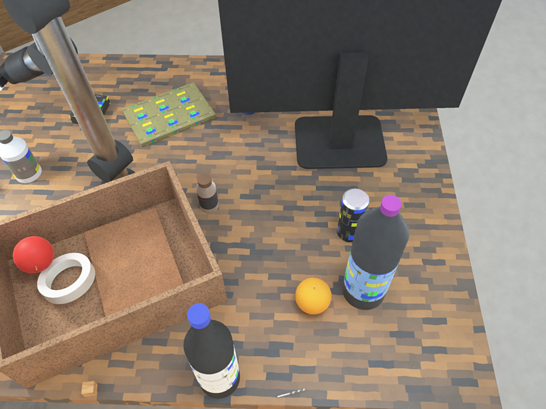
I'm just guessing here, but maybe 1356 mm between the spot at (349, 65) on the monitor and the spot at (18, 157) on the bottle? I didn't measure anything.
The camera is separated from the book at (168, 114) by 1304 mm.
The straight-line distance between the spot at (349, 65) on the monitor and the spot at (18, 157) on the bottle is 758 mm.
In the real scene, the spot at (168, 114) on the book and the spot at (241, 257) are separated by 465 mm, point to point.
